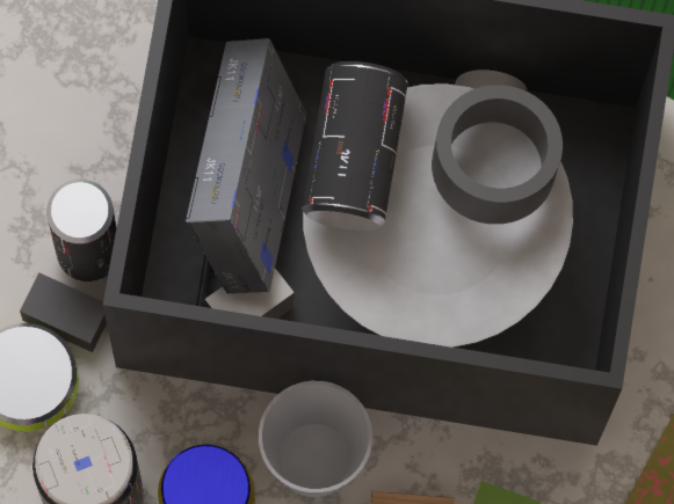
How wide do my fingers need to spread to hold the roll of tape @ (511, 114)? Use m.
0.1
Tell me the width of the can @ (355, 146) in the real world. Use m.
0.06
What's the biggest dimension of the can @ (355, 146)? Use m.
0.13
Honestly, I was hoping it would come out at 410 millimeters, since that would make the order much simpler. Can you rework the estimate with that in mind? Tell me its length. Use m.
0.13
